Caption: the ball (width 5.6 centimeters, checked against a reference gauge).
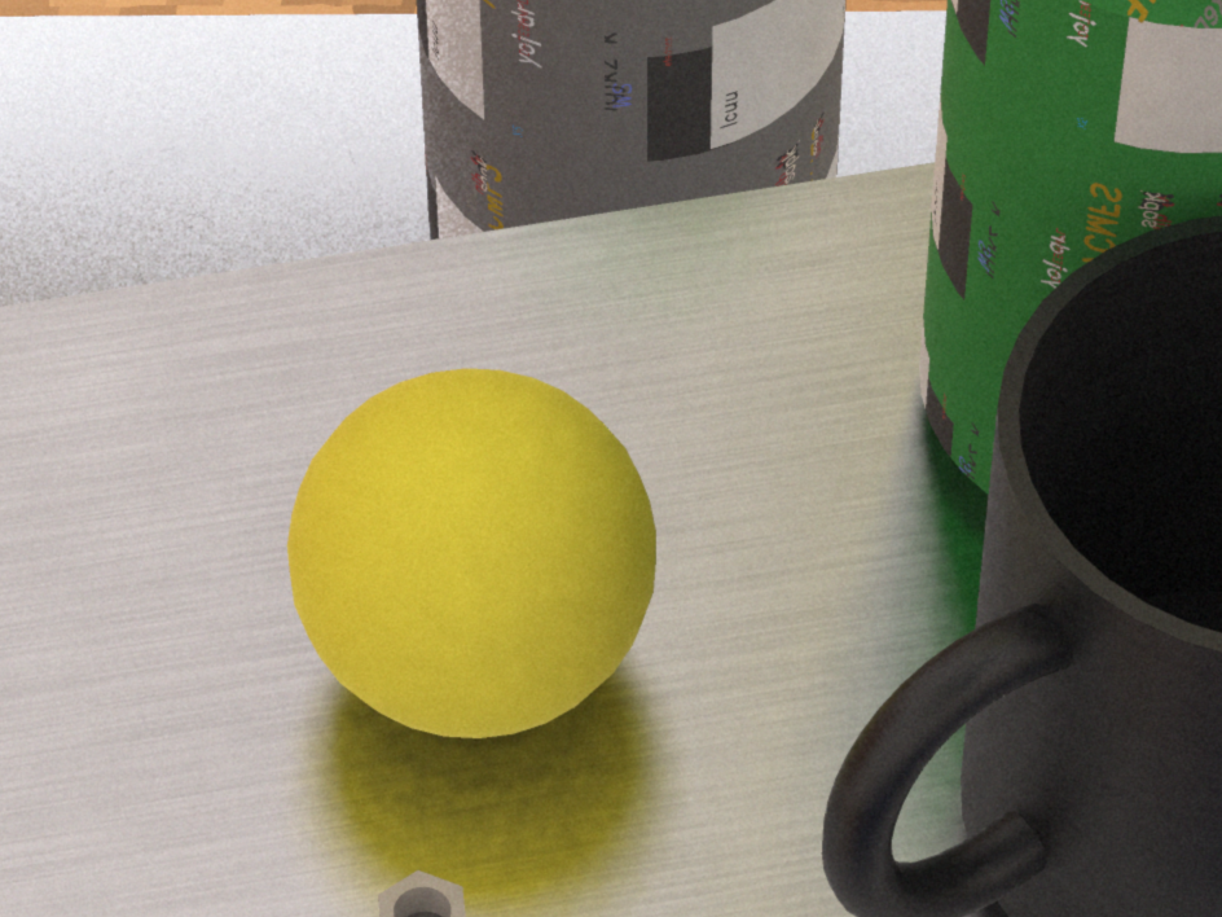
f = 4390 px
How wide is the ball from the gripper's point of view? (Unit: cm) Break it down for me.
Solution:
Physical span ≈ 5.6 cm (given)
So the width is 5.6 cm.
